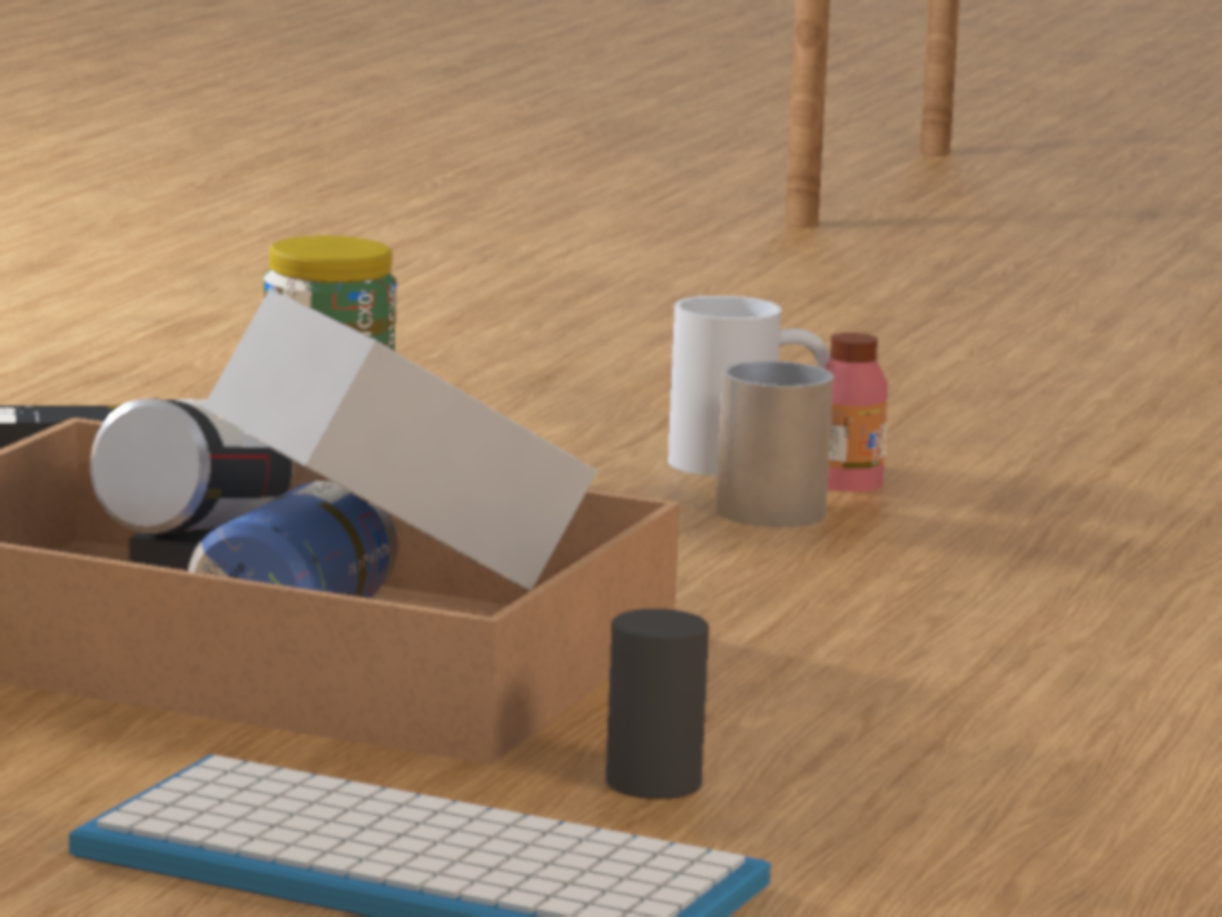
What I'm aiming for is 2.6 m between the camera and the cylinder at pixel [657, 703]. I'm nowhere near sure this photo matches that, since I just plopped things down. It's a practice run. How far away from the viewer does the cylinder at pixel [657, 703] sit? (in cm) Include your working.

Physical size ≈ 9.2 cm
Opposite edges: (652, 797), (661, 610)
Size in pixels = √((661 - 652)² + (797 - 610)²) = 187 px
Focal length ≈ 4240 px
Depth = focal length × physical size / size in pixels = 4240 × 9.2 / 187 = 208.6 cm
